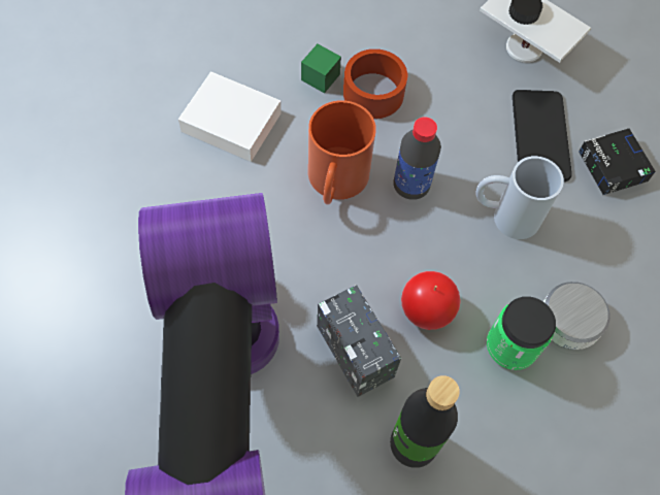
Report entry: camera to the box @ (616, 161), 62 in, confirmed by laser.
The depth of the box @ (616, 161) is 62 in.
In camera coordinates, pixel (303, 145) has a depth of 64 in.
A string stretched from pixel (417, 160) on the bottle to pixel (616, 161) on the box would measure 17 in.
